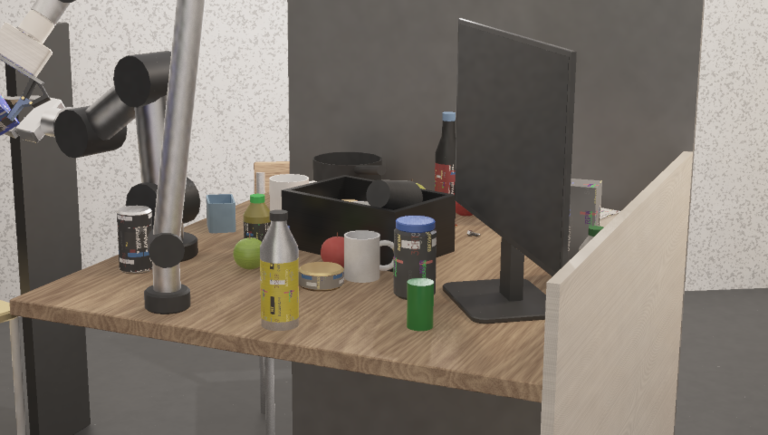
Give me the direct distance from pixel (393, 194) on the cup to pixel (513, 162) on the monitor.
0.41 m

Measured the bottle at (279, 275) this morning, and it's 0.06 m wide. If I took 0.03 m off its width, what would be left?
0.03 m

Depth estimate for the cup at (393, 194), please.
2.33 m

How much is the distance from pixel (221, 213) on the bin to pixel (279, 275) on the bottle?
0.64 m

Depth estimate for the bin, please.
2.53 m

